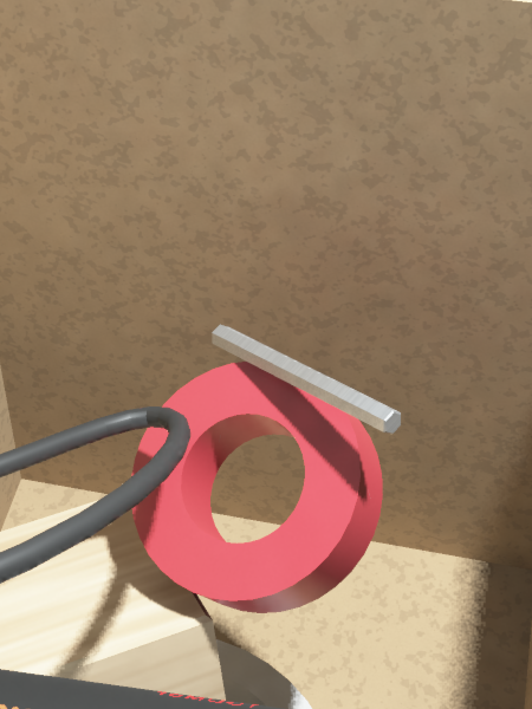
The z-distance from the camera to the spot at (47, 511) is 19 inches.
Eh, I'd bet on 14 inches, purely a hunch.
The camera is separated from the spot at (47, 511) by 19 inches.
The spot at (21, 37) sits 14 inches from the camera.
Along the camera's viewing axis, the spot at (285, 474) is 18 inches out.
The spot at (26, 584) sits 14 inches from the camera.
